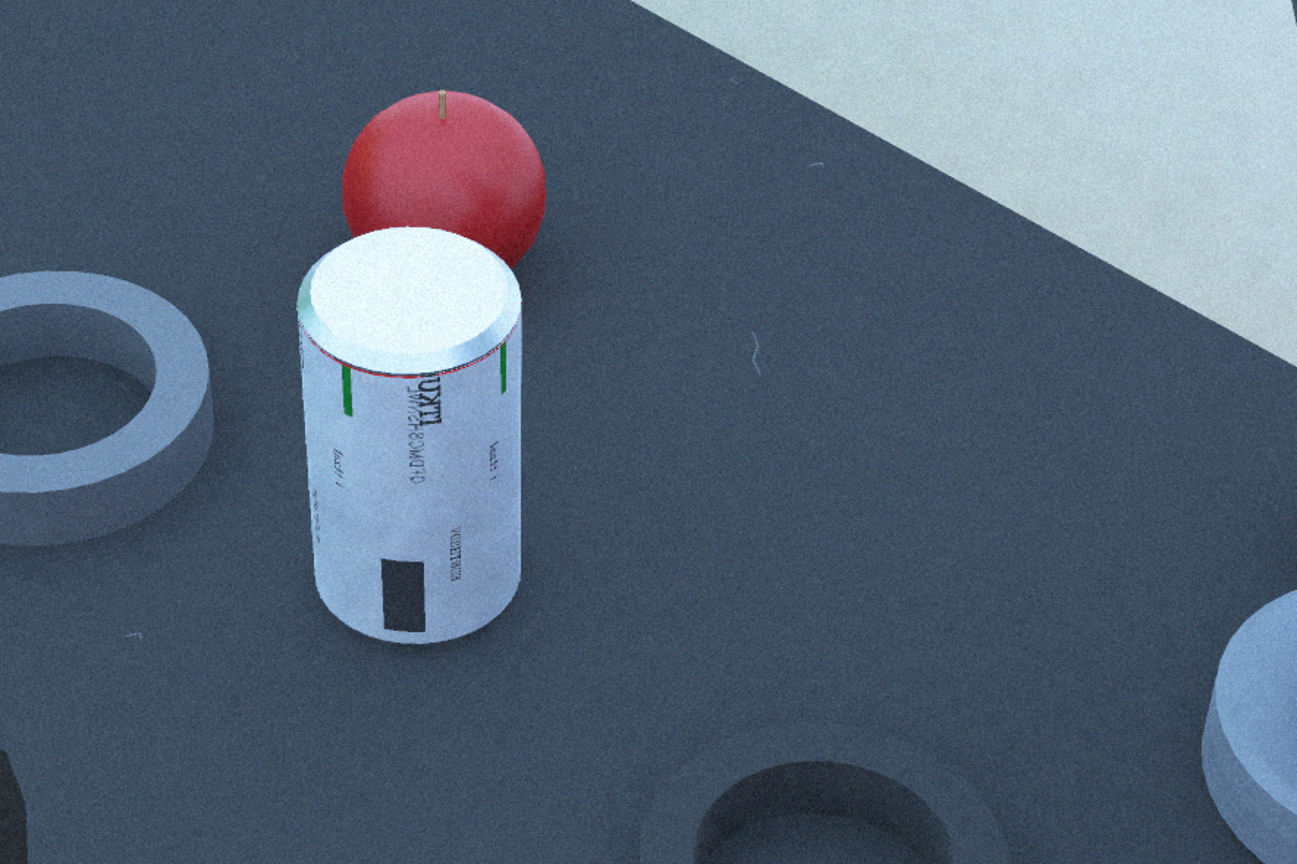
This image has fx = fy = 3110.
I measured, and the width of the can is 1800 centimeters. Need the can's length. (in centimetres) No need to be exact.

Maybe 13 centimeters.

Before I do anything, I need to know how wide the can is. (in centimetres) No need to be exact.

I think there's been a mix-up: it looks like 6 centimeters, not 1800 centimeters.

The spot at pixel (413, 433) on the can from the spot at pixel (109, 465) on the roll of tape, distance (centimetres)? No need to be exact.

Roughly 14 centimeters.

